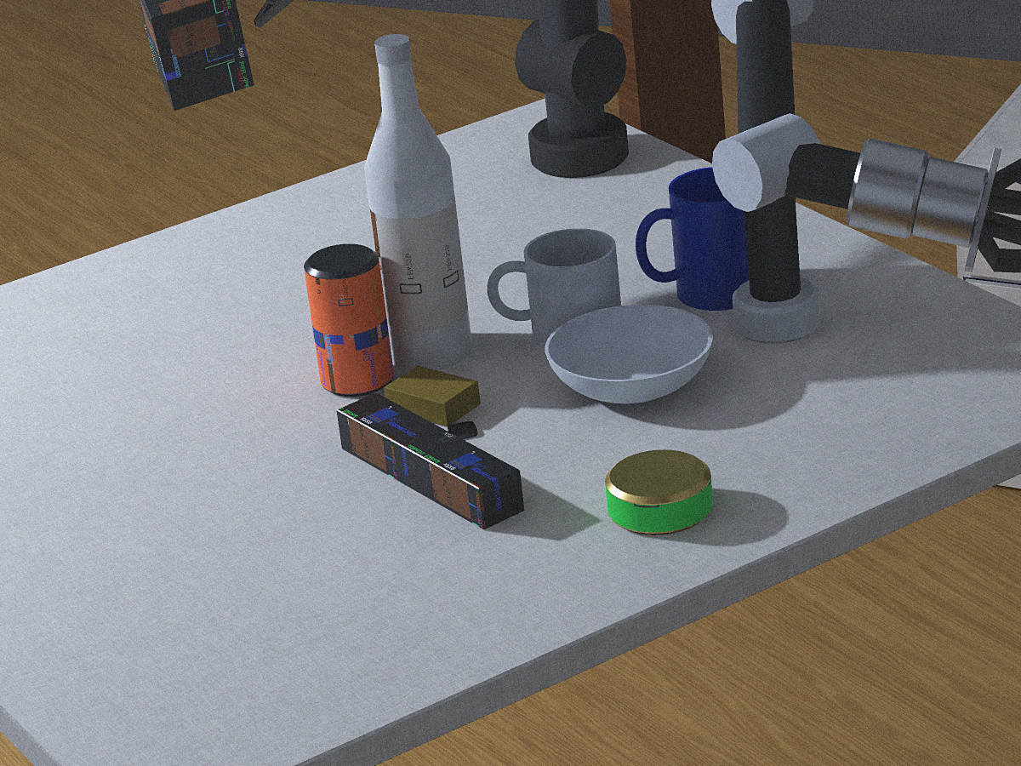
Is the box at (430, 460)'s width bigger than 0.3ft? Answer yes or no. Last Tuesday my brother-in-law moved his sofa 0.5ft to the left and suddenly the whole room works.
no
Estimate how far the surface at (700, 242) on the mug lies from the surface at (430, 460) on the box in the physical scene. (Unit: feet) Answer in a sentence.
It's about 1.3ft.
